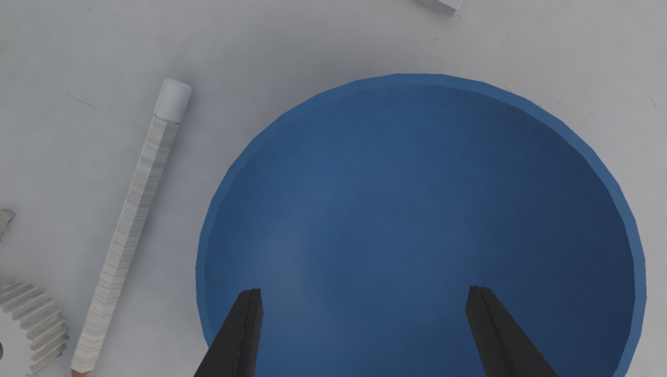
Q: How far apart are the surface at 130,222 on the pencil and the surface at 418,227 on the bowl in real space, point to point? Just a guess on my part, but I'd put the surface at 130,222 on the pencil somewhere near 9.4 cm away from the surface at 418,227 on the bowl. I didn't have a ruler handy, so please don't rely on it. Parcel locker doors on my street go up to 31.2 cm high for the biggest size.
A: Around 11 cm, point to point.
